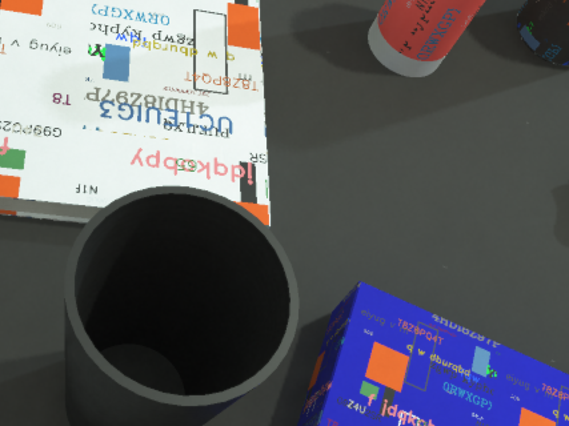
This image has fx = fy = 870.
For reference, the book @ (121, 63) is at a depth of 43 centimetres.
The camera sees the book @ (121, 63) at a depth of 43 centimetres.
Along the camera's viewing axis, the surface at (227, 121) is 43 centimetres out.
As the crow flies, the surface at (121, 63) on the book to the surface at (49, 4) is 5 centimetres.
